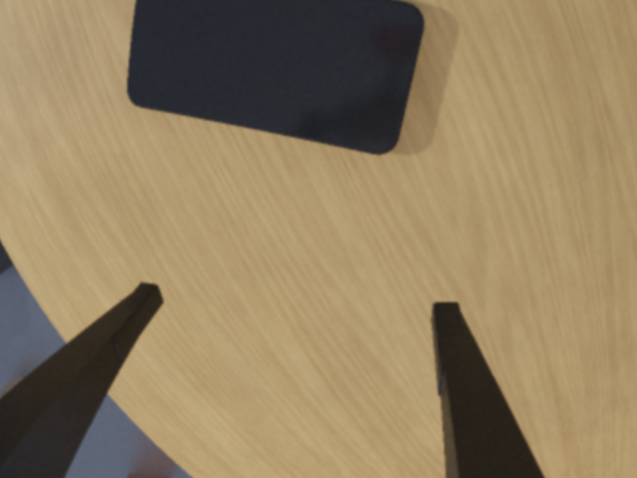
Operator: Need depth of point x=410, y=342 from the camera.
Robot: About 229mm.
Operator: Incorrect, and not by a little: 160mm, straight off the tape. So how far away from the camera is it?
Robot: According to the information above, 160mm.
